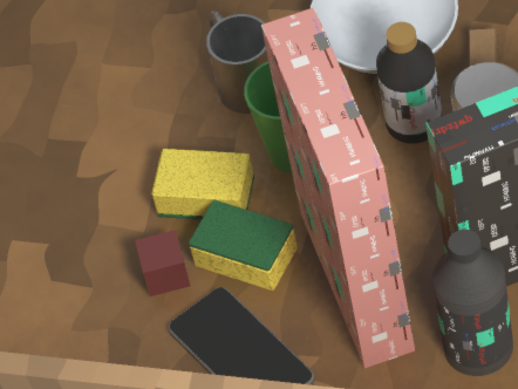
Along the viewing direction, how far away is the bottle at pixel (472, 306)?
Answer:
Approx. 290 cm.
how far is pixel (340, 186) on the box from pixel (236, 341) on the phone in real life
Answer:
Approx. 32 cm.
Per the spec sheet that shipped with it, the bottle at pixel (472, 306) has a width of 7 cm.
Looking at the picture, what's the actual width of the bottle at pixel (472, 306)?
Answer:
7 cm.
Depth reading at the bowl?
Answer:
Approx. 338 cm.
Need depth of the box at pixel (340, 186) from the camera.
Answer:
Approx. 287 cm.
